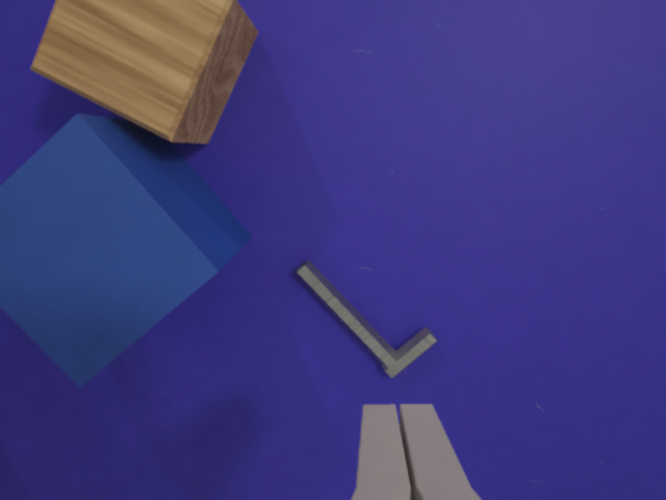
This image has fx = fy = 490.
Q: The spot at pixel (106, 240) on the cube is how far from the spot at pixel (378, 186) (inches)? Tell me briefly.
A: It's about 4.1 inches.
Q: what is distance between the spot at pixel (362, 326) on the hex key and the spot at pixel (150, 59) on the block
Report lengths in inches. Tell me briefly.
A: Around 4.9 inches, point to point.
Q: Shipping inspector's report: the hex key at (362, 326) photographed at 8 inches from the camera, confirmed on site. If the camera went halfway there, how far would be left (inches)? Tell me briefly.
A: That comes to 4 inches.
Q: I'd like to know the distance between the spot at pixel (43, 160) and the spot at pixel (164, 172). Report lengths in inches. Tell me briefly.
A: I get 1.4 inches.
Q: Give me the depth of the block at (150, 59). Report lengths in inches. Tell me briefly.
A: The depth is 5.8 inches.
